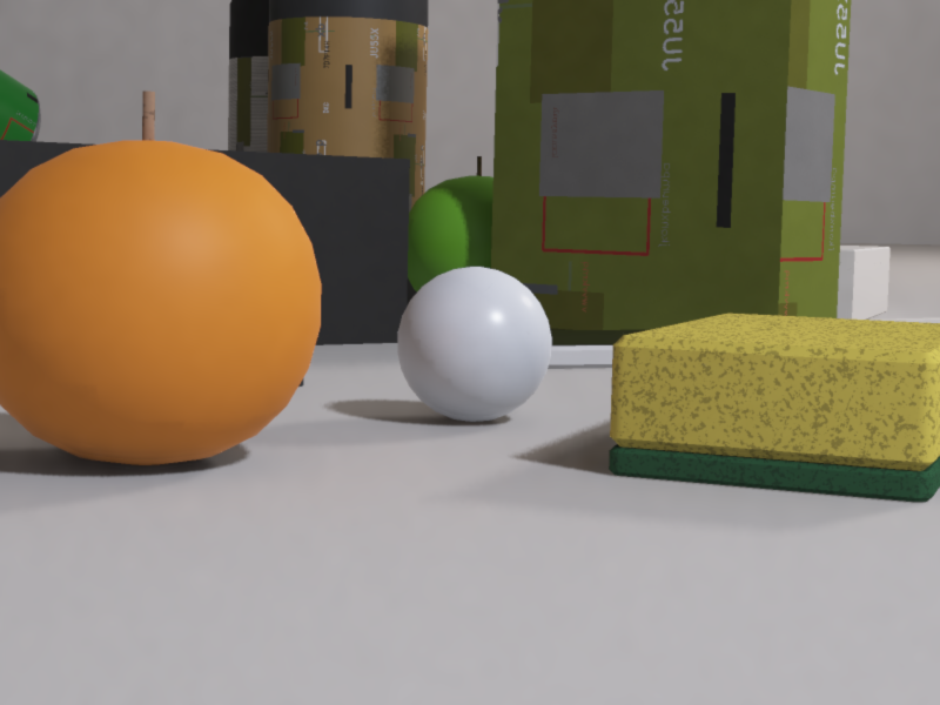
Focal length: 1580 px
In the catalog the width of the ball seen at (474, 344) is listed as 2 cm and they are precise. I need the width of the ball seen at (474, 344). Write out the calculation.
Real size ~ 2.0 cm (from the question)
There's nothing to calculate: the width is 2.0 cm.
